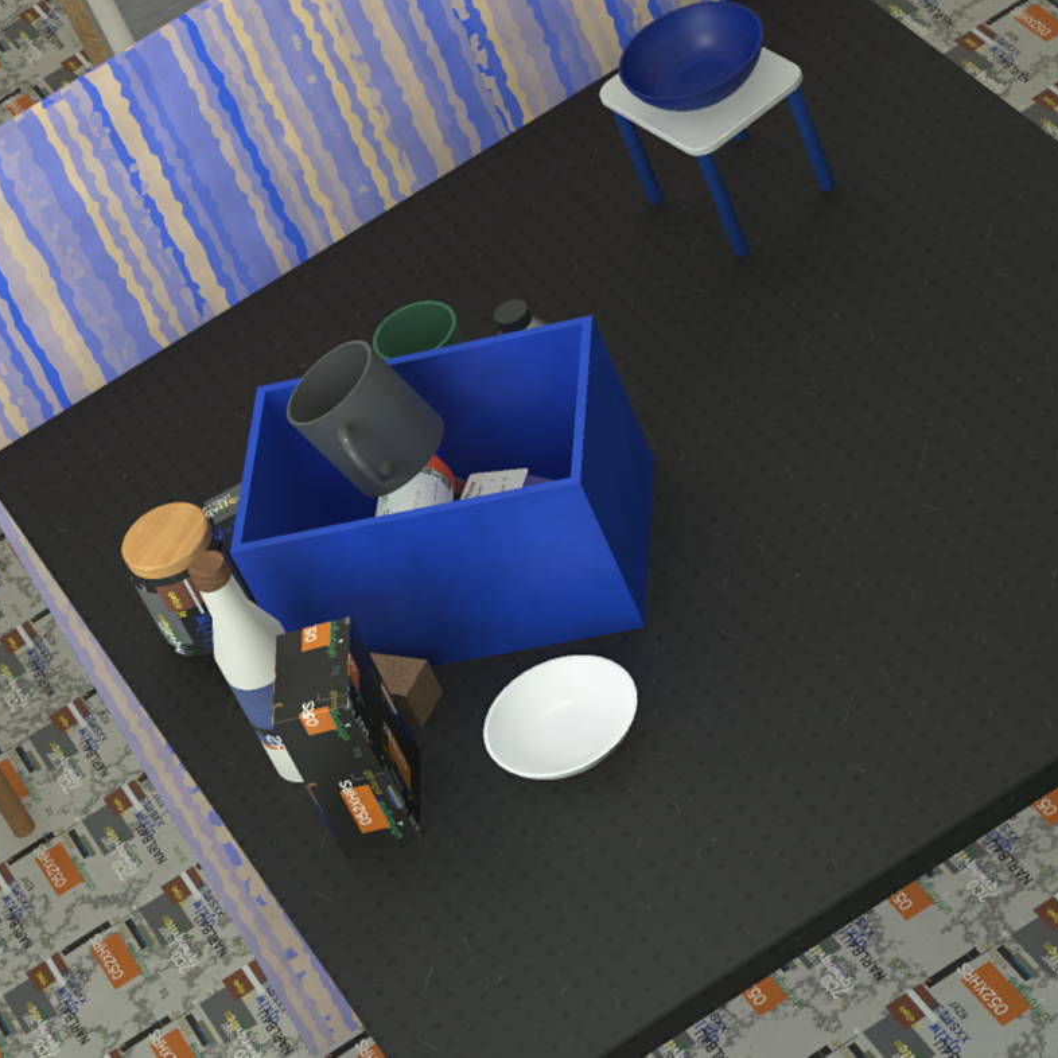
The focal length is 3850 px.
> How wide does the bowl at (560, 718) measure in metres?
I'd say 0.13 m.
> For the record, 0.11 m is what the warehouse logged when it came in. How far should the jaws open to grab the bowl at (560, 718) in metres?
0.11 m, going by the figure you gave.
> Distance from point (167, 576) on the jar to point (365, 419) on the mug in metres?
Straight line: 0.21 m.
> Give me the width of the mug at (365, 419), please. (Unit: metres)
0.08 m
